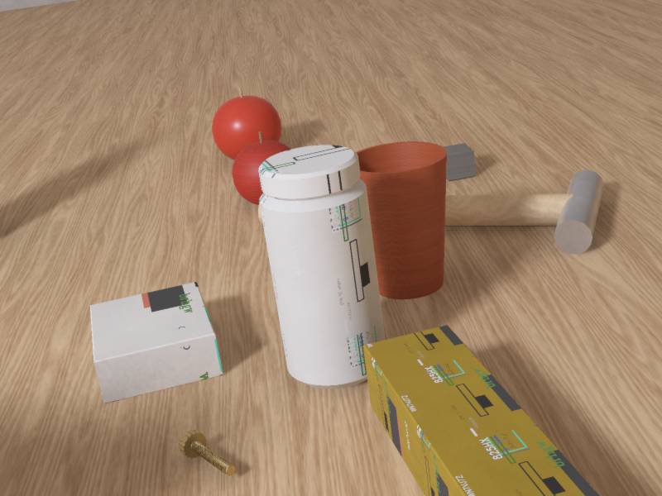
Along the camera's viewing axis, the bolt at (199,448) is 50.8 cm out.
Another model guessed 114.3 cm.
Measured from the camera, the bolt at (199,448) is 50.8 cm away.
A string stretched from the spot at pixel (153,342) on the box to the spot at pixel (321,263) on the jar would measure 12.7 cm.
